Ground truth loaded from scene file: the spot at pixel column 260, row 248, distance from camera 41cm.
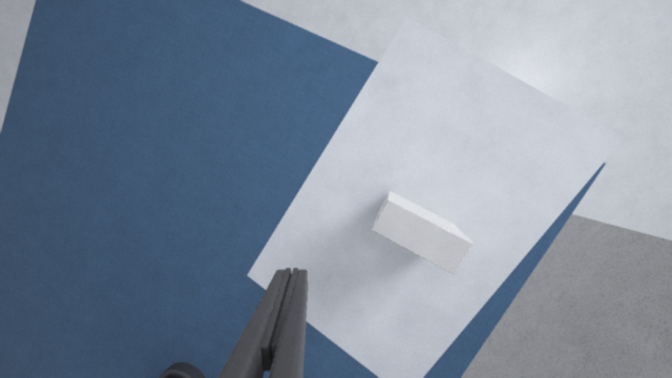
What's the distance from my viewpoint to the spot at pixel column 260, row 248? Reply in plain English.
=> The camera is 41cm from the spot at pixel column 260, row 248.
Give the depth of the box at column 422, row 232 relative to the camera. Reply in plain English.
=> 26.6cm from the camera.
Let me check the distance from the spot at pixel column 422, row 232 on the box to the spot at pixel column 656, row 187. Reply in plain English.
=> Straight line: 118.4cm.
